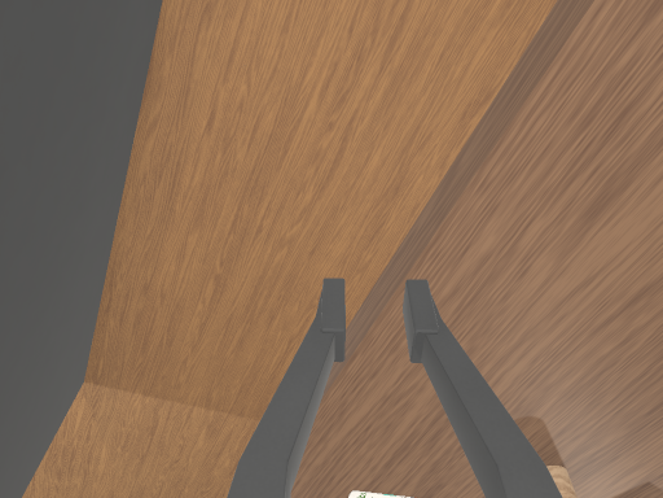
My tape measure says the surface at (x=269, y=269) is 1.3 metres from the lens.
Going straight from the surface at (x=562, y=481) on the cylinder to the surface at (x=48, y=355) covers 1.055 metres.
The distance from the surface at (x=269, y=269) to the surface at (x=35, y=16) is 0.863 metres.
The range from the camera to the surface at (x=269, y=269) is 1.3 metres.
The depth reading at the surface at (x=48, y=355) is 1.037 metres.
